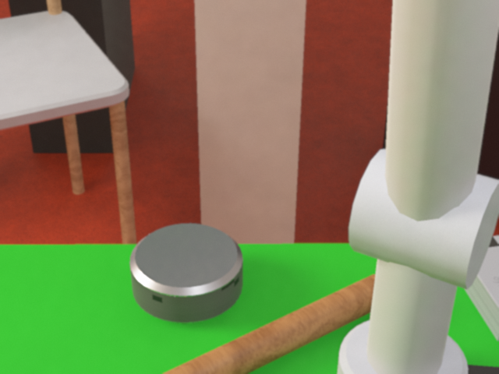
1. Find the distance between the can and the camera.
0.599 m.
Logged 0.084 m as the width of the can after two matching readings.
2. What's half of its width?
0.042 m.
